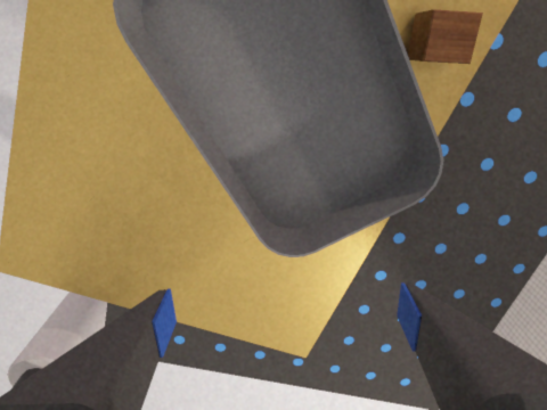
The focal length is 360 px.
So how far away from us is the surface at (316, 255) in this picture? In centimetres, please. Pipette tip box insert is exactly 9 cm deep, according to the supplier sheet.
Somewhere near 45 centimeters.
